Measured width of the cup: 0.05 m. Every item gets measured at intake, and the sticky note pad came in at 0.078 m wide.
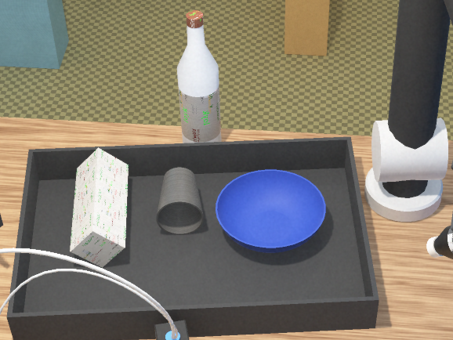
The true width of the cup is 0.05 m.
